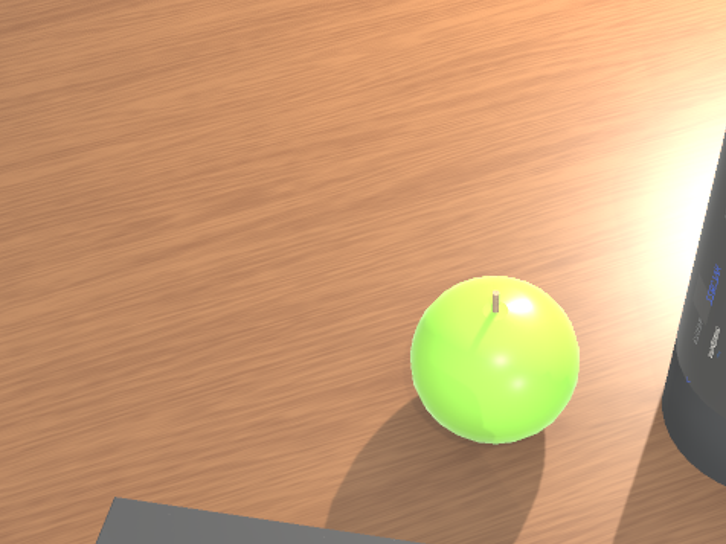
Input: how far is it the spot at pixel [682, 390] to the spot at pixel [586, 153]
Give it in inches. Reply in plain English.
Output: About 6.7 inches apart.
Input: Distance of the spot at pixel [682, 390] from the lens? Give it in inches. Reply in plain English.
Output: 15.2 inches, roughly.
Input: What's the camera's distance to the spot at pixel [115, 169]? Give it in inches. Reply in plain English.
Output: Estimated at 21.3 inches.
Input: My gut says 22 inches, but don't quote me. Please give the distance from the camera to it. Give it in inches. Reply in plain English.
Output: I'd estimate 21.3 inches.
